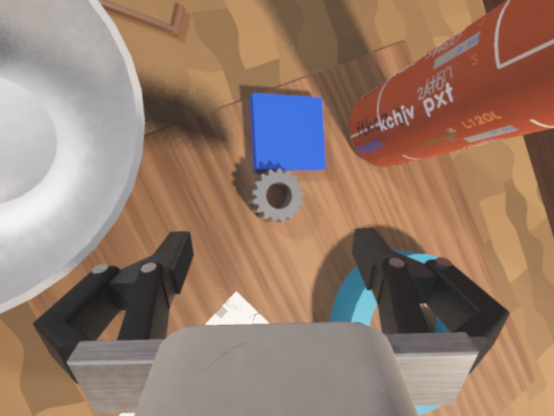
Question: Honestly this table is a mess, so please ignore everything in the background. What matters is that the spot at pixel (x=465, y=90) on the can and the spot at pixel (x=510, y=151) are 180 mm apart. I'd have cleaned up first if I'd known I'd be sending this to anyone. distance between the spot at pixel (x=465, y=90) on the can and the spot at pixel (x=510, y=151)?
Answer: 180 mm

